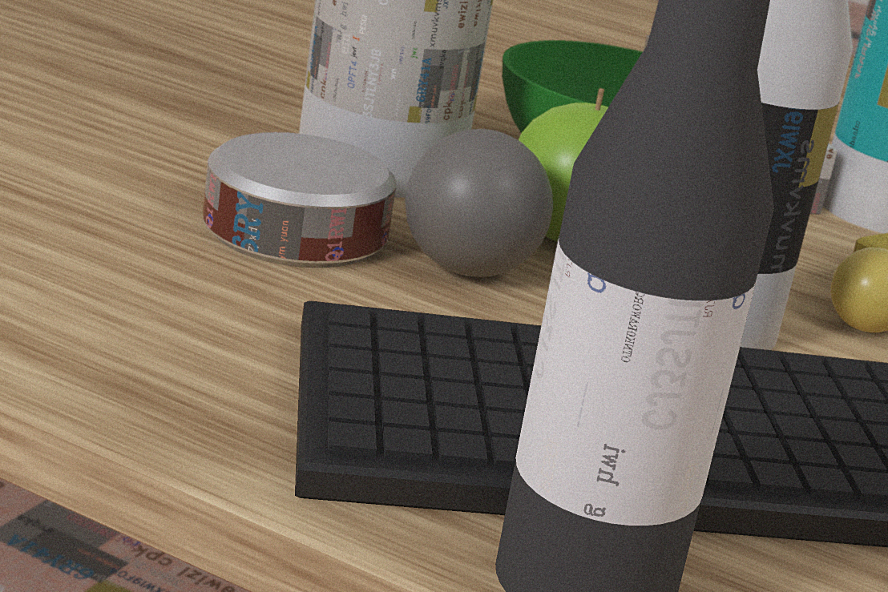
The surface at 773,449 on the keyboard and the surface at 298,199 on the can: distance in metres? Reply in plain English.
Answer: The distance from the surface at 773,449 on the keyboard to the surface at 298,199 on the can is 0.236 m.
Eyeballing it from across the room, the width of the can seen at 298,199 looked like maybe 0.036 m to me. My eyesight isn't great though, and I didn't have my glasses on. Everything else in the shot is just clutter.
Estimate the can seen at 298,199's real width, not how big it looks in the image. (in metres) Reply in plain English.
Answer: The width across the can seen at 298,199 works out to 0.082 m.
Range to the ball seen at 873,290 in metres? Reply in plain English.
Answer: Along the camera's viewing axis, the ball seen at 873,290 is 0.728 m out.
